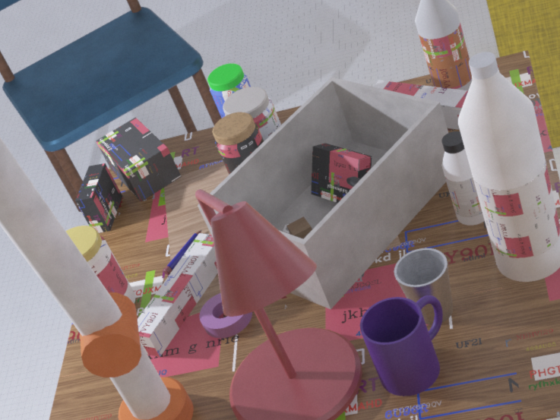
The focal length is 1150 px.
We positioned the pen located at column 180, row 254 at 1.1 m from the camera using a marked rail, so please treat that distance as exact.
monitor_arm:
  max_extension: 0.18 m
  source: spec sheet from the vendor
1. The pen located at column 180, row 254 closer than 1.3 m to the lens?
yes
